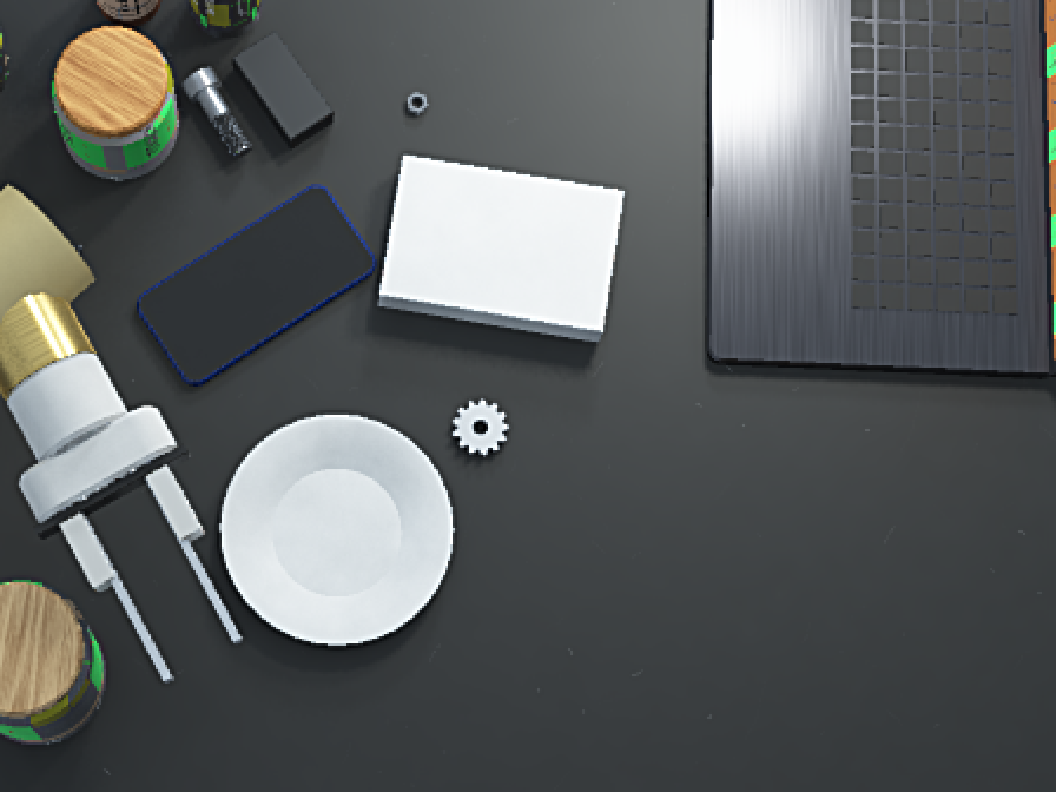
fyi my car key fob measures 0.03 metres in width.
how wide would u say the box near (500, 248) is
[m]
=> around 0.1 metres
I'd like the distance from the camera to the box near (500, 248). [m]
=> around 1.9 metres
